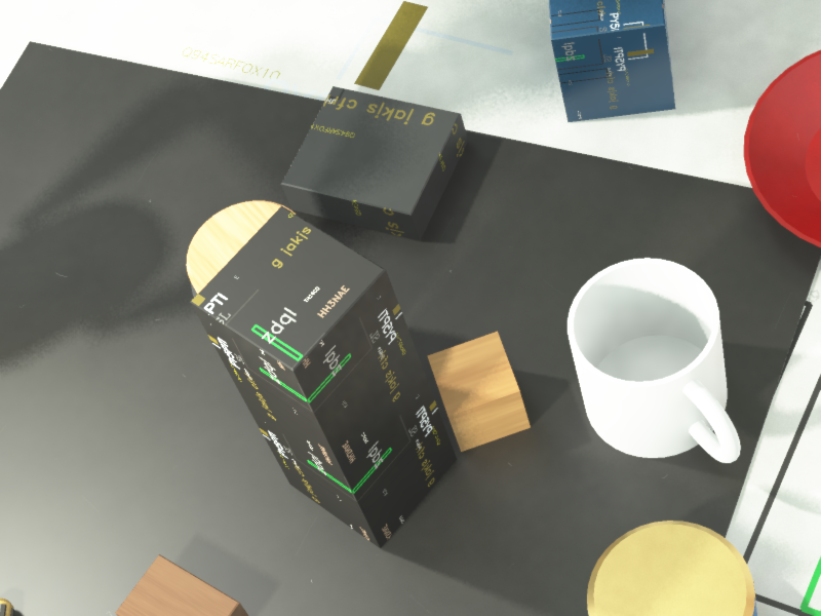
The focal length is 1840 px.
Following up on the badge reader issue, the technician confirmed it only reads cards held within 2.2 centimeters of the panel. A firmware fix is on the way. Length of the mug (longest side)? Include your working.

Depth ≈ 100.1 cm
Edge pixels: (633, 260), (664, 456)
Size in pixels = sqrt((664 - 633)^2 + (456 - 260)^2) = 198 px
Real size = depth * size in pixels / focal length = 100.1 * 198 / 1840 = 10.8 cm
